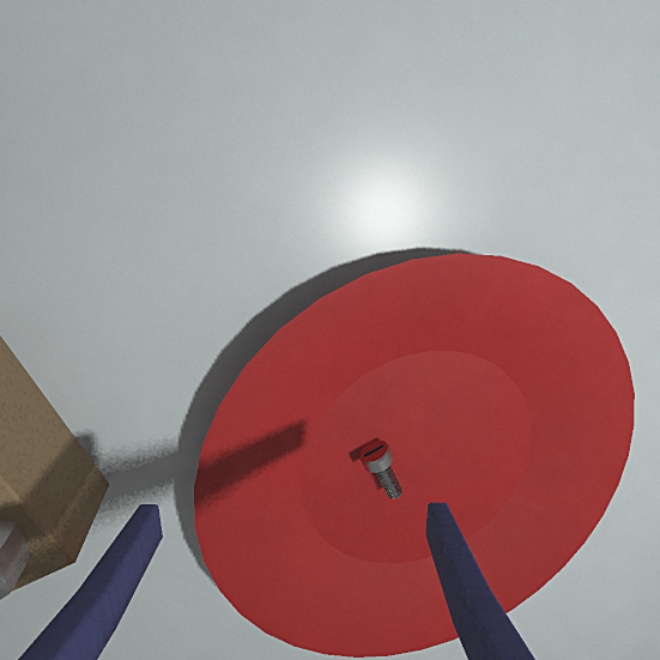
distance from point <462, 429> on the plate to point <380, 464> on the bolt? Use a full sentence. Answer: A string stretched from point <462, 429> on the plate to point <380, 464> on the bolt would measure 2.1 in.
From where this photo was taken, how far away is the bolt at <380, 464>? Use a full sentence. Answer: The bolt at <380, 464> has a depth from the camera of 7.3 in.
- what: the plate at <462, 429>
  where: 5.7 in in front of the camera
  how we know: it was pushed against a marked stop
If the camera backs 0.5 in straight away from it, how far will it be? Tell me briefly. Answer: That comes to 6.2 in.
